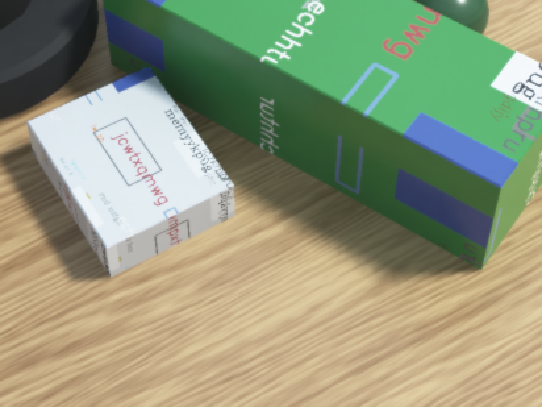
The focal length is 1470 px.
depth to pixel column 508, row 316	27 inches
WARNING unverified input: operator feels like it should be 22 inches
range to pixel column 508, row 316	27 inches
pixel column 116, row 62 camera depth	30 inches
